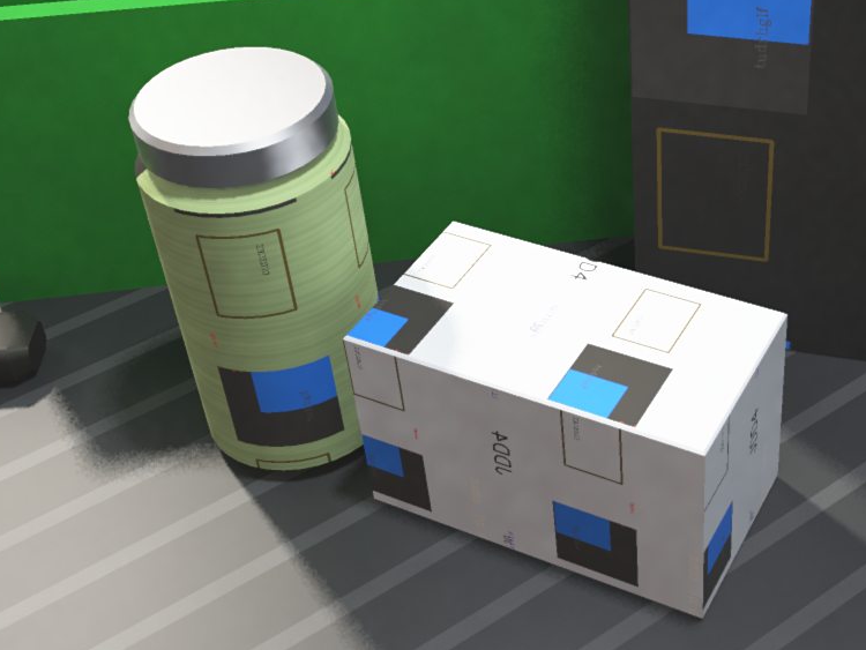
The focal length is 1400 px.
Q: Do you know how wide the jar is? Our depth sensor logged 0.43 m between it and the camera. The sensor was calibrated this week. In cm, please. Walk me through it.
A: Distance = 43.0 cm, as given
Endpoints: (169, 286), (366, 229)
Span in the image = sqrt((366 - 169)^2 + (286 - 229)^2) = 205 px
Real span = distance * span in the image / focal length = 43.0 * 205 / 1400 = 6.3 cm
